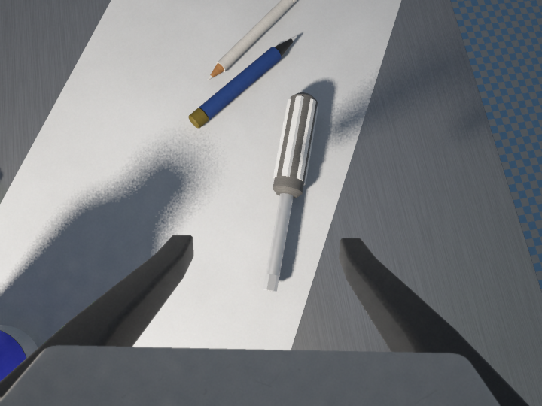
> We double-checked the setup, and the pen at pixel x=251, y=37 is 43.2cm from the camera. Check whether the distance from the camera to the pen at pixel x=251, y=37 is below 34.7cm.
no
